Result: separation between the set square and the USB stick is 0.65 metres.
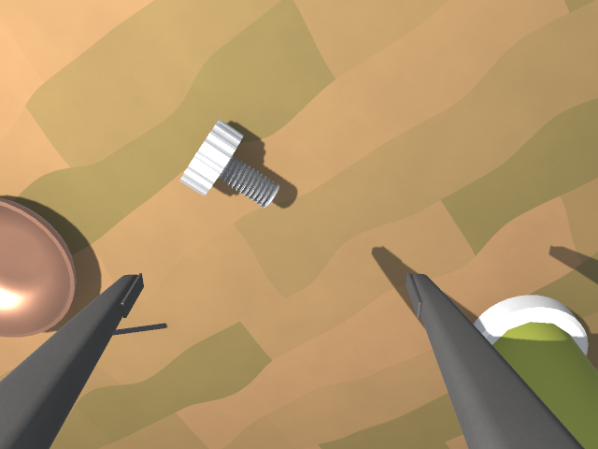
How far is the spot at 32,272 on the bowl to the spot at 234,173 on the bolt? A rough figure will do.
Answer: 0.19 metres
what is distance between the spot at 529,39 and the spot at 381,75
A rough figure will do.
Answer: 0.09 metres
